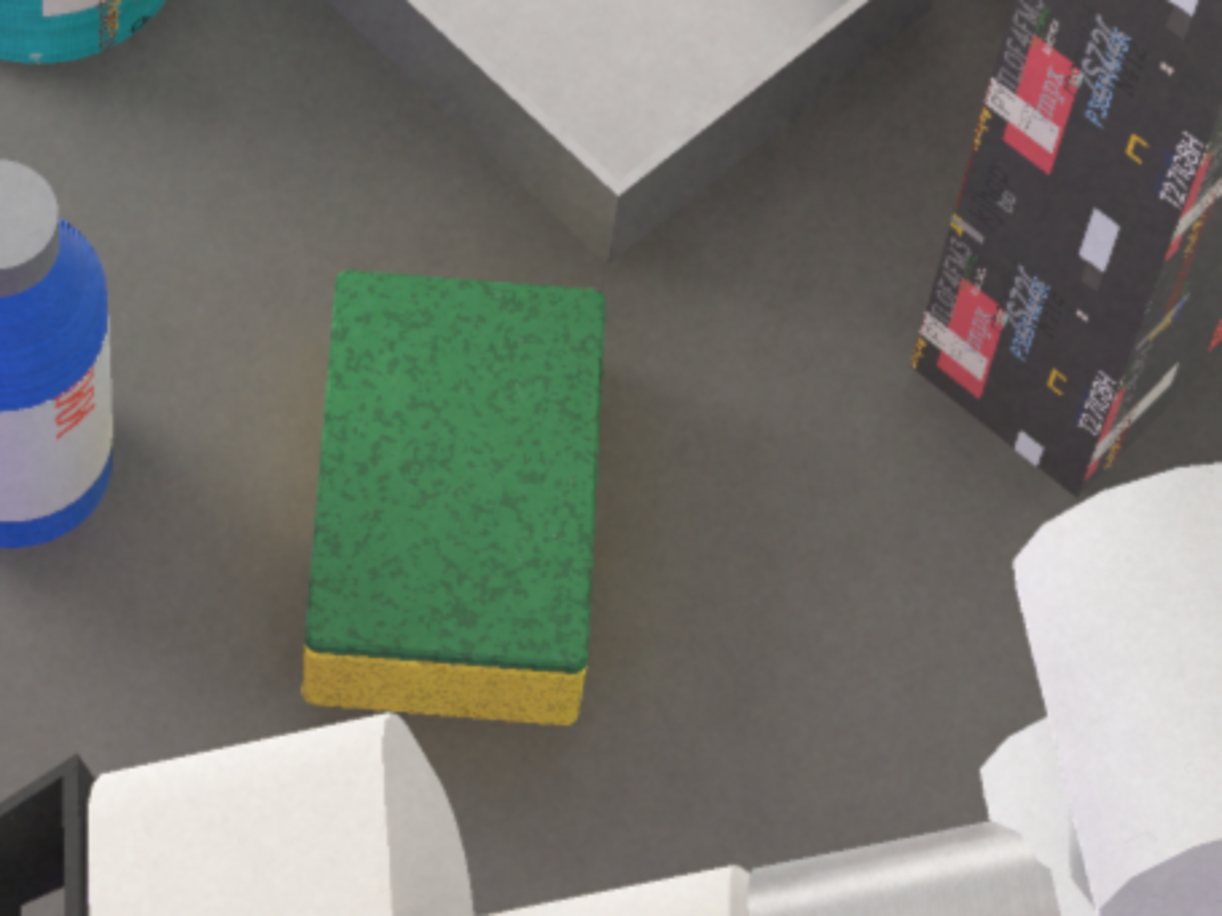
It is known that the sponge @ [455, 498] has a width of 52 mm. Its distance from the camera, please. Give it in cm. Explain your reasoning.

Real span: about 5.2 cm (as stated)
Opposite edges: (317, 485), (595, 508)
Span in pixels = sqrt((595 - 317)^2 + (508 - 485)^2) = 279 px
Focal length: about 4450 px
Distance = focal length * real span / span in pixels = 4450 * 5.2 / 279 = 82.9 cm
